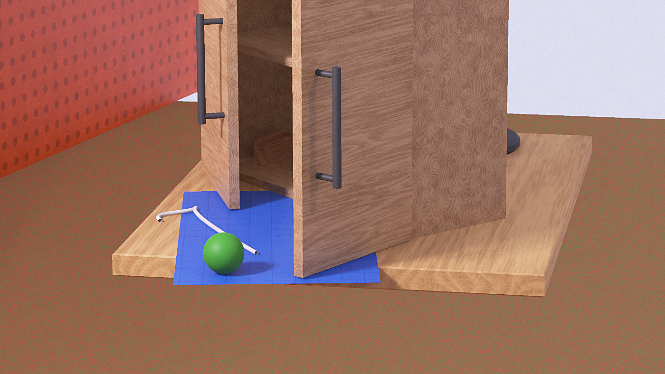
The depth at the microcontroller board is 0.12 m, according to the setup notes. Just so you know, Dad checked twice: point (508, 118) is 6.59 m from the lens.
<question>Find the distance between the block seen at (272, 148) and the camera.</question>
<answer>~2.99 m</answer>
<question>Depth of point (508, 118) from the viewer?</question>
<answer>6.59 m</answer>
